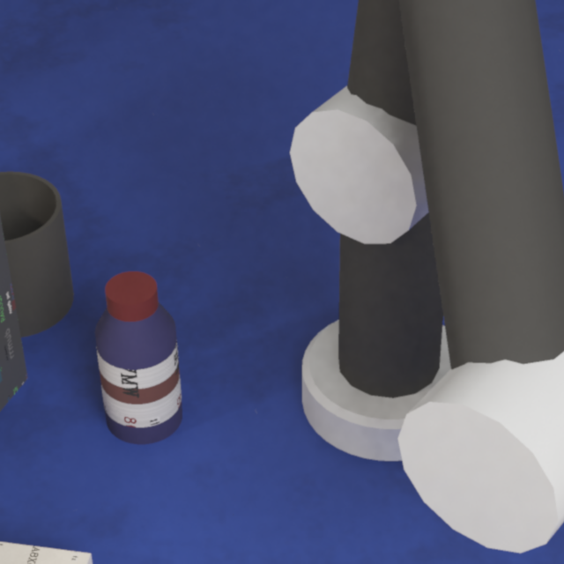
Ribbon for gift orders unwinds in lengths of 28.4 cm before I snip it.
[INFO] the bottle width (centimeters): 4.6
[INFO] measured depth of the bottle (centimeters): 87.5
